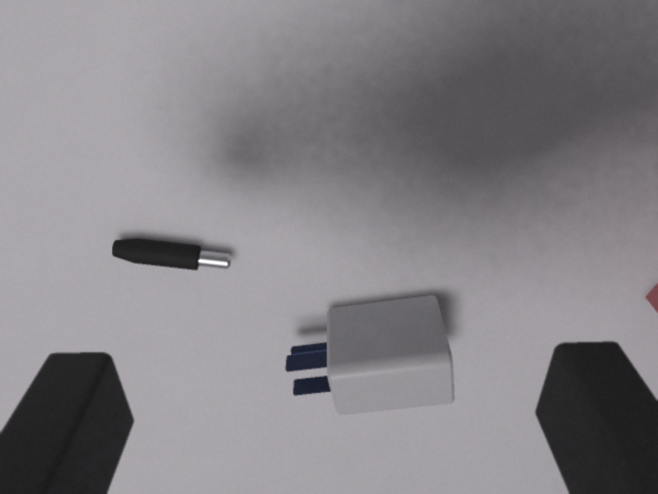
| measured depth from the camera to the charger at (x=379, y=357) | 16 cm |
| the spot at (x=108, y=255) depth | 18 cm |
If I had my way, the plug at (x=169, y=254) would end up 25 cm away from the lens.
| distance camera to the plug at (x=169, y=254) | 17 cm |
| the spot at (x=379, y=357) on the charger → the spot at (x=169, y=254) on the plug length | 8 cm |
